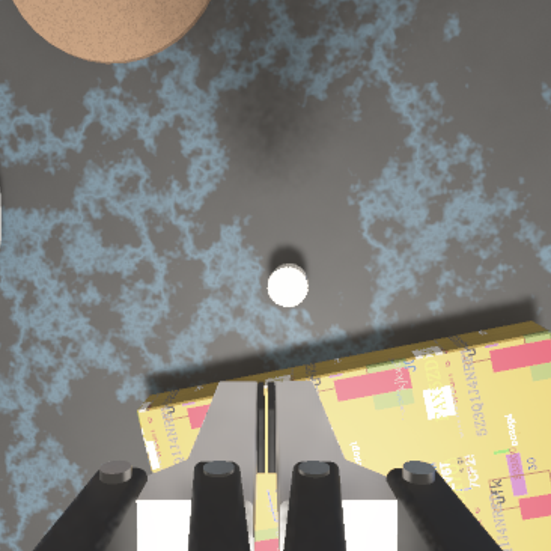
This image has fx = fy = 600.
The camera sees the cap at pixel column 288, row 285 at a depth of 25.5 centimeters.
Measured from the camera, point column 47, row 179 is 27.2 centimeters away.
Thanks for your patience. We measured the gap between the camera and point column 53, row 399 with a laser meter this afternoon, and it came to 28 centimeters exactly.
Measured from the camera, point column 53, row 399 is 28 centimeters away.
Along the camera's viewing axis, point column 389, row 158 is 25.8 centimeters out.
